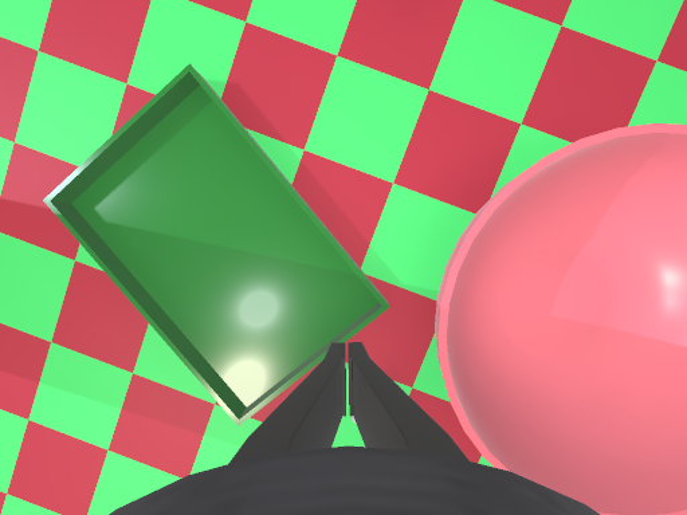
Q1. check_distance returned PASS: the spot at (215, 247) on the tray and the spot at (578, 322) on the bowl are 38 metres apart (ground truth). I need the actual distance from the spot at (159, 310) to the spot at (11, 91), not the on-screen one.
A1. Approximately 0.14 metres.

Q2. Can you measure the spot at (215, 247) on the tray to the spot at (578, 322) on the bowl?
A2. It looks closer to 0.192 metres, so I'd double-check that 38 metres.

